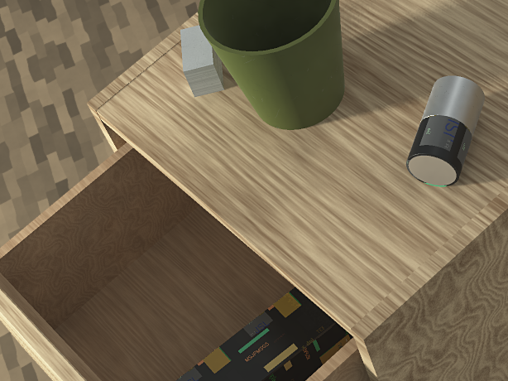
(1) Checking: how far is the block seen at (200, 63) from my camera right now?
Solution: about 85.3 centimetres
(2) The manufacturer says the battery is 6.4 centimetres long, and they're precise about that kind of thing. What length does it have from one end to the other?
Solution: 6.4 centimetres
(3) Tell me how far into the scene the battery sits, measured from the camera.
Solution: about 71.1 centimetres
